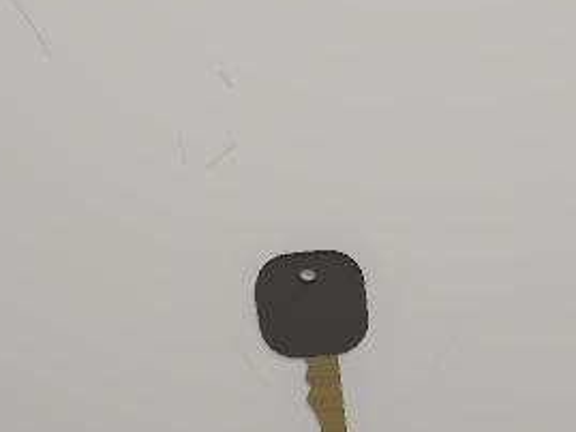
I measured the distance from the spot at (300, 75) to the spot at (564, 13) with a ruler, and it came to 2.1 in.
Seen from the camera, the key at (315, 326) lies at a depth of 6.6 in.
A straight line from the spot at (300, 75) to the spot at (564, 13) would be 2.1 in long.
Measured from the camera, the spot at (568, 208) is 6.2 in away.
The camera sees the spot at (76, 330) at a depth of 6.9 in.
